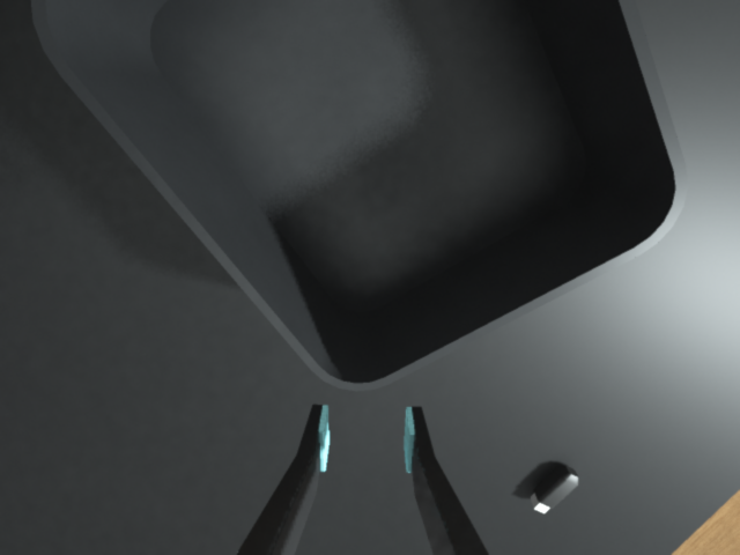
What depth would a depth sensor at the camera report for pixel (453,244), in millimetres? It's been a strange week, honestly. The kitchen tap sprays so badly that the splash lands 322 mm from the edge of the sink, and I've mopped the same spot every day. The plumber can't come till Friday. Its depth is about 291 mm.
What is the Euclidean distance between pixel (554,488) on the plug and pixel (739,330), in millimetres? Straight line: 203 mm.
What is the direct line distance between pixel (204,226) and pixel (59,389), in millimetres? Approximately 259 mm.
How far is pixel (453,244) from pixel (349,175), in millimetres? Roughly 88 mm in a straight line.
